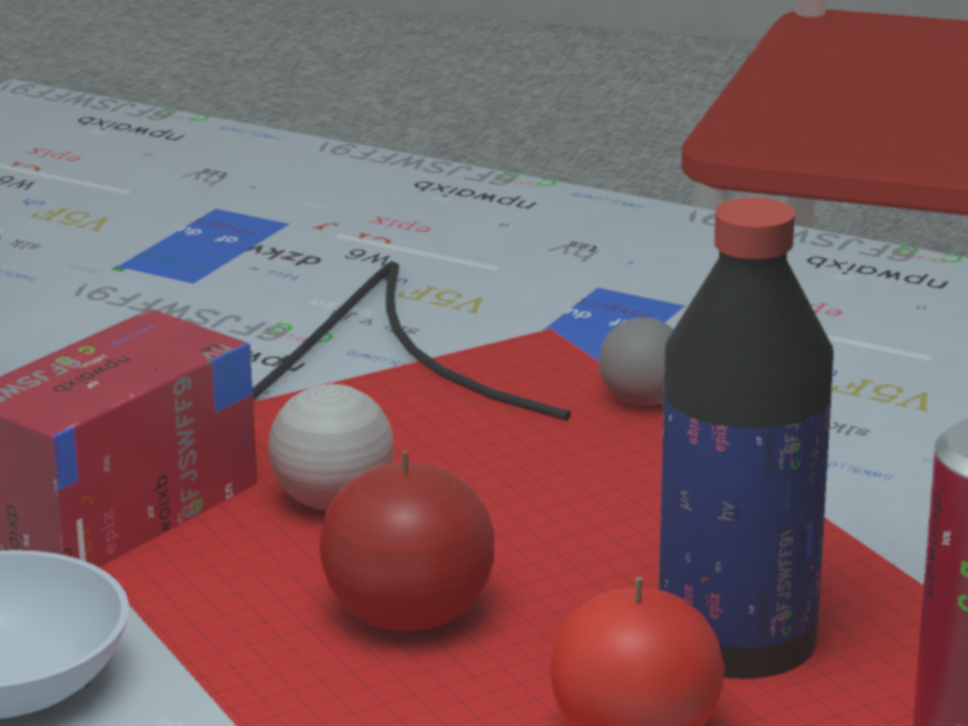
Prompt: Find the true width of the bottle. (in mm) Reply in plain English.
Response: Roughly 64 millimeters.

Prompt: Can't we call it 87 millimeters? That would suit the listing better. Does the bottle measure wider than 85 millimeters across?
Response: No

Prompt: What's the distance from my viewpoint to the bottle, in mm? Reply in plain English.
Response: It's 1015 millimeters away.

